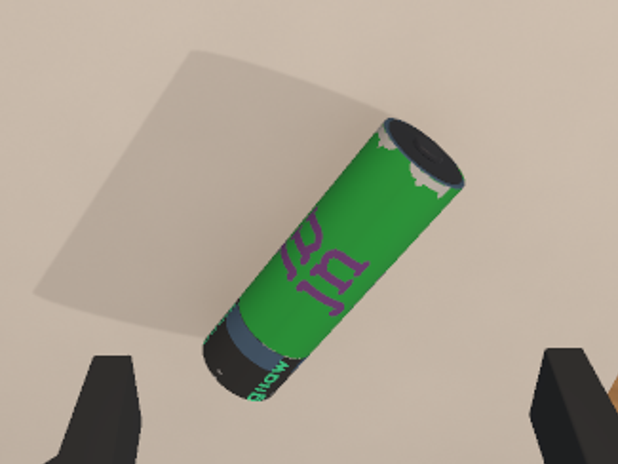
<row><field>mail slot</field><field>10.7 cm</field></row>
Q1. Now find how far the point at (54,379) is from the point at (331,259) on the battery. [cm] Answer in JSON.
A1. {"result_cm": 8.6}

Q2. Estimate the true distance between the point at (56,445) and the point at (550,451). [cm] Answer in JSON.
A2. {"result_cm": 14}

